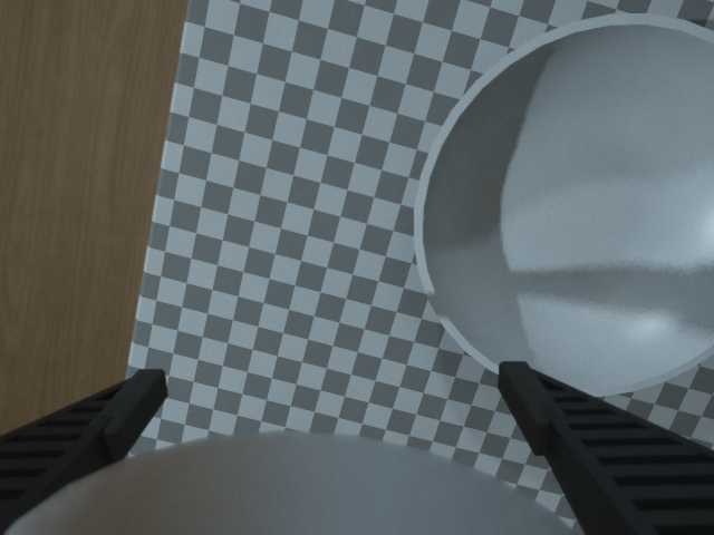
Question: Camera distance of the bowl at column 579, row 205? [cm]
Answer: That's 18.7 cm.

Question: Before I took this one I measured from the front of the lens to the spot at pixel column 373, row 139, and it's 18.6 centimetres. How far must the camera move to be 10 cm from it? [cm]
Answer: That would be 8.6 cm.

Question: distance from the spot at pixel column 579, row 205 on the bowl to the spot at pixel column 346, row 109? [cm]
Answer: It comes to 9.4 cm.

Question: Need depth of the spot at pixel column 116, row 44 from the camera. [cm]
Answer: It's 98.8 cm away.

